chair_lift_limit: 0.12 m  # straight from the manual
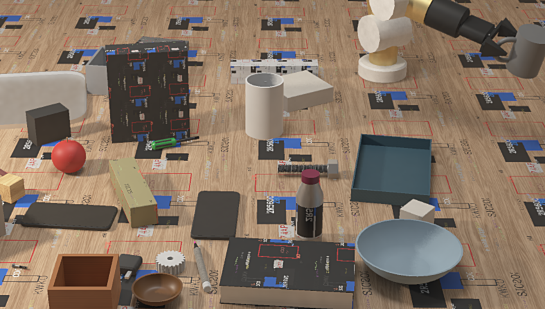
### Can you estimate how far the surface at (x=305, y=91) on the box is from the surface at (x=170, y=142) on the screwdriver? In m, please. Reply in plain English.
Somewhere around 0.34 m.

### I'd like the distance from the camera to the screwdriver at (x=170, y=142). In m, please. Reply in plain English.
2 m, roughly.

